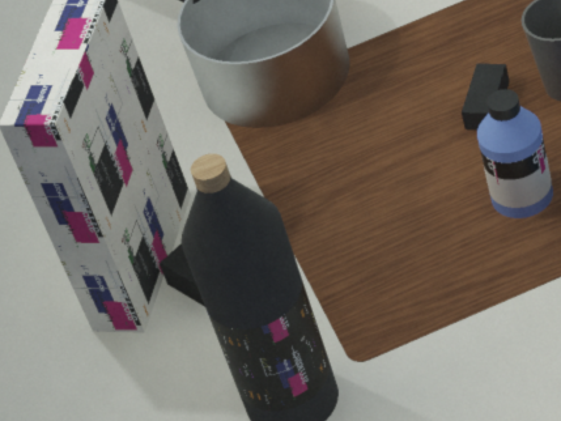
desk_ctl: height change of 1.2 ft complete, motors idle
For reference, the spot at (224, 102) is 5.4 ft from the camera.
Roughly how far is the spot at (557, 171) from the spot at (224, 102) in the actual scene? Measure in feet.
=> 0.9
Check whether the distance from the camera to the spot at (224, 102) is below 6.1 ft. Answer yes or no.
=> yes
